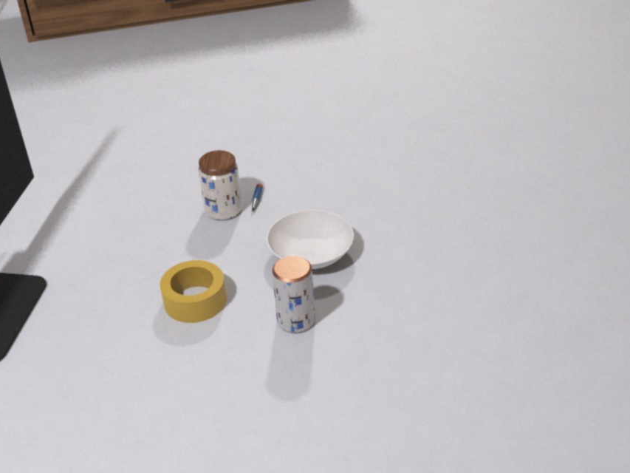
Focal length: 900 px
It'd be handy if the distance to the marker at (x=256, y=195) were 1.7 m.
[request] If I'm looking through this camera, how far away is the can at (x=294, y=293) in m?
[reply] 1.47 m
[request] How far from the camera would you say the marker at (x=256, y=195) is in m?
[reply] 1.82 m
